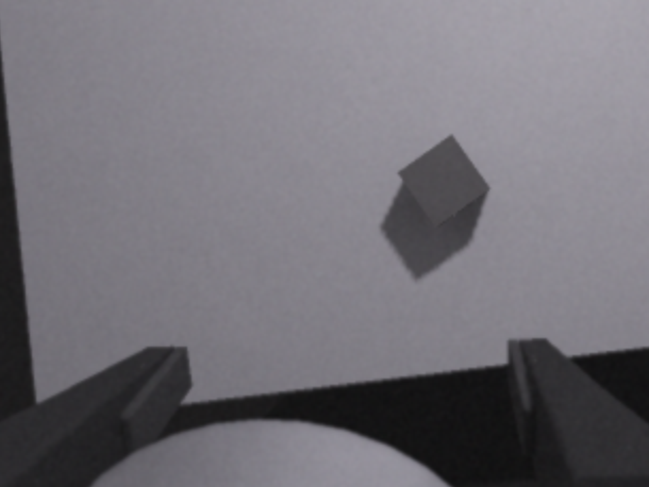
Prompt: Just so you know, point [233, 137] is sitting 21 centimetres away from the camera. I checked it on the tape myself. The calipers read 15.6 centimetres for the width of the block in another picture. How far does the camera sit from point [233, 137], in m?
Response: 0.21 m.

